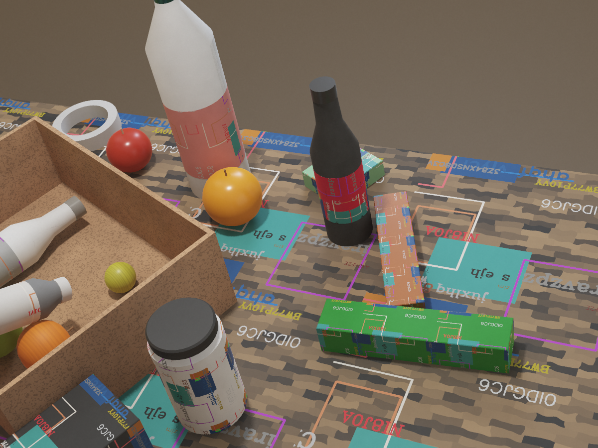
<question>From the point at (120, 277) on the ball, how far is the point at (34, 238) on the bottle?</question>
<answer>15 cm.</answer>
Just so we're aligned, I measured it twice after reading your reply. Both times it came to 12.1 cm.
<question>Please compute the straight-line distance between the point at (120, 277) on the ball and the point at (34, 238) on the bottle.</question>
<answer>12.1 cm.</answer>
